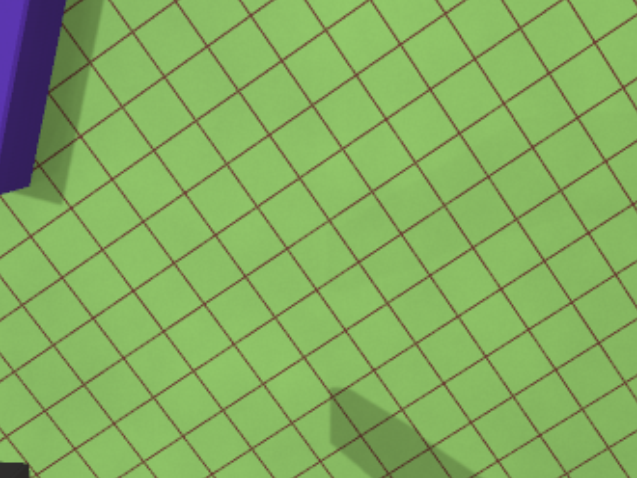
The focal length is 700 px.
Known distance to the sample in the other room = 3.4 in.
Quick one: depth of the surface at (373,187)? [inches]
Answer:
The surface at (373,187) sits 7.6 in from the camera.
